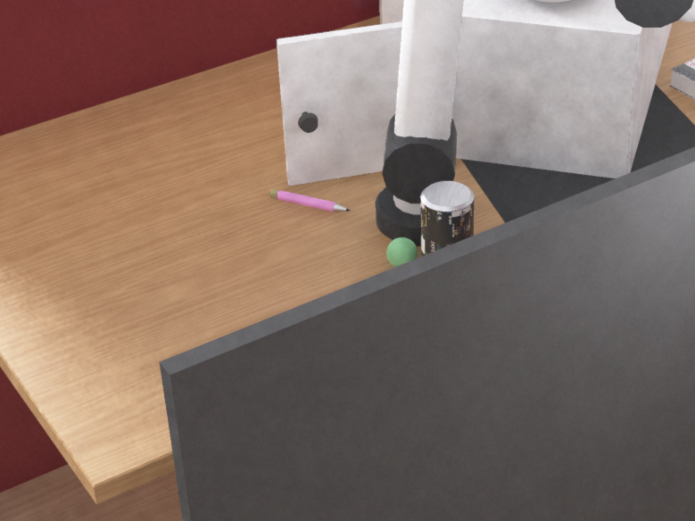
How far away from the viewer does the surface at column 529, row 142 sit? It's 7ft away.
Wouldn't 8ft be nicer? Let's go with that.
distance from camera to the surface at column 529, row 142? 7ft, roughly.
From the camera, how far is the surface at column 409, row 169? Somewhere near 6ft.
